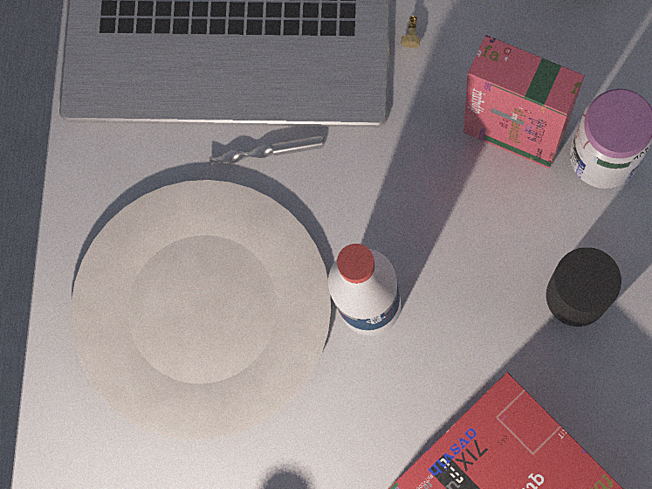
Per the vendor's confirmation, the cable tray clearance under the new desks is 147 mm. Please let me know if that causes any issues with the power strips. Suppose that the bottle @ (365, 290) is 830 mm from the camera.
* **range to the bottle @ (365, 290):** 830 mm.
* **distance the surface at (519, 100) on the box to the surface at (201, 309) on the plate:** 294 mm.
